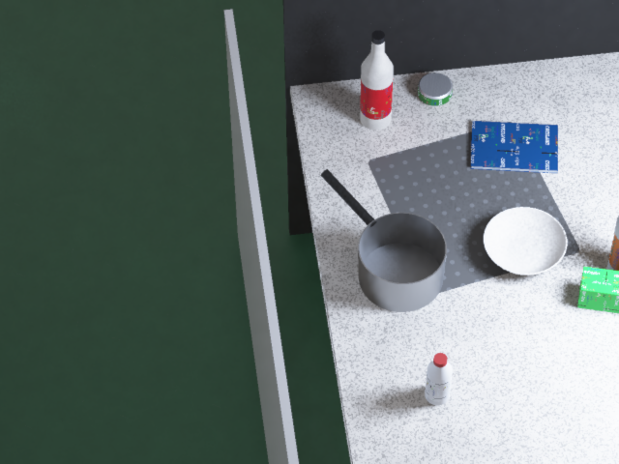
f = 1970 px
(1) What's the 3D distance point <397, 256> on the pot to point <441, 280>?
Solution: 0.5 feet
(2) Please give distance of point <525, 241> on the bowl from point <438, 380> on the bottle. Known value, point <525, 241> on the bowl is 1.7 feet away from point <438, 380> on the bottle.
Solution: 1.7 feet
